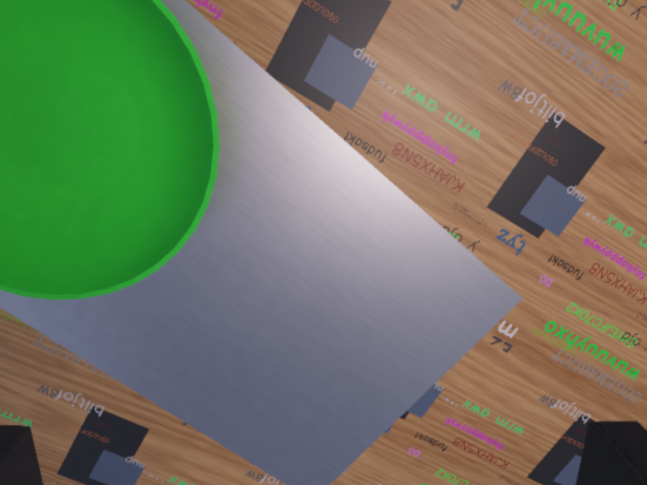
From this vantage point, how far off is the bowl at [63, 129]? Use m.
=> 0.278m
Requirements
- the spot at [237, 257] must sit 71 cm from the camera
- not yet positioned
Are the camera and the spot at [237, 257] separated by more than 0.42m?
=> Nope
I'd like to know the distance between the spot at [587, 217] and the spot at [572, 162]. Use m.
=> 0.041m
